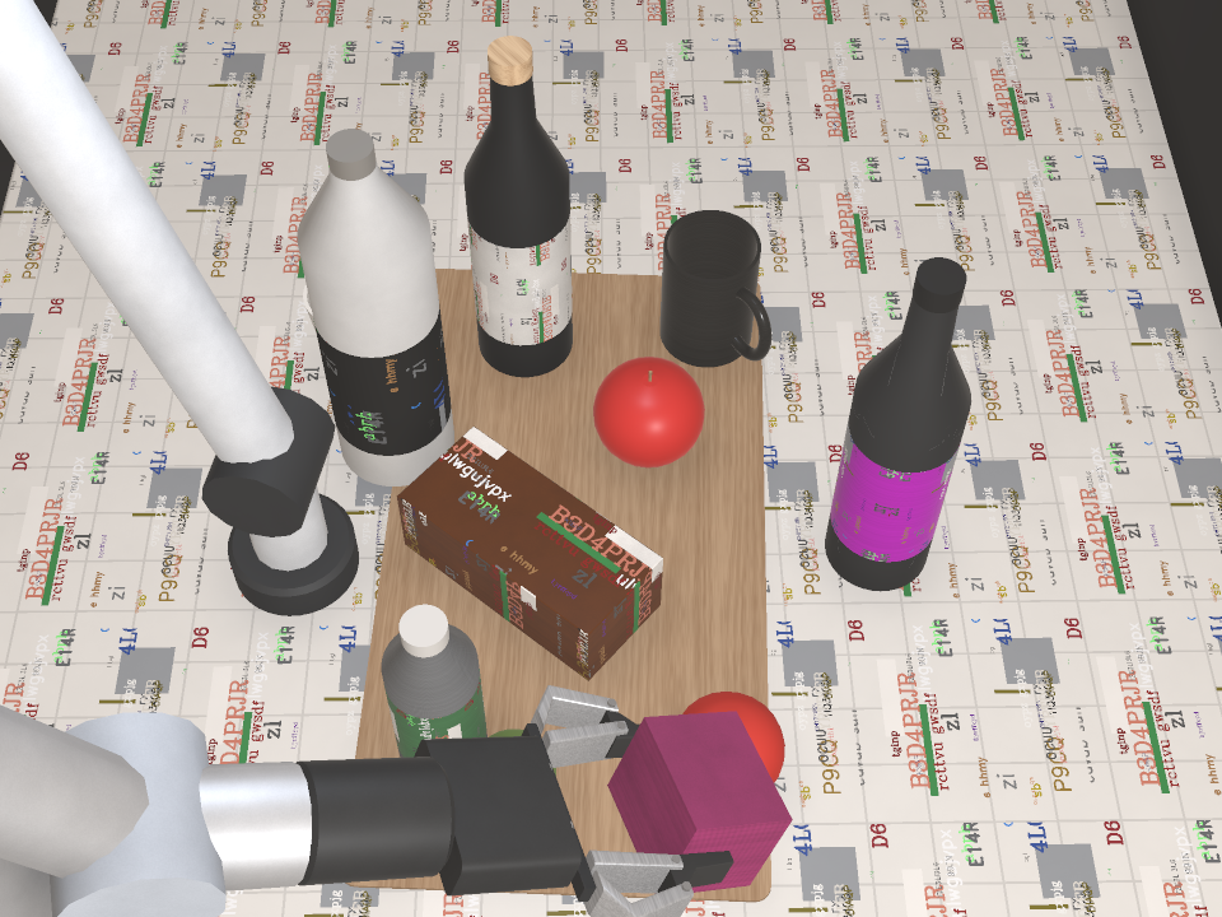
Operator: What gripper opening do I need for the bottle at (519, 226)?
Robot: About 7.4 cm
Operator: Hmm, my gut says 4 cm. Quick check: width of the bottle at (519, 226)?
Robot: About 7.4 cm
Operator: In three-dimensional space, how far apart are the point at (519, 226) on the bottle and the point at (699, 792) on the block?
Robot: About 52.7 cm
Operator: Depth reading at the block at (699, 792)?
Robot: About 81.7 cm
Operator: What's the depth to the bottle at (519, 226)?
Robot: About 121.7 cm
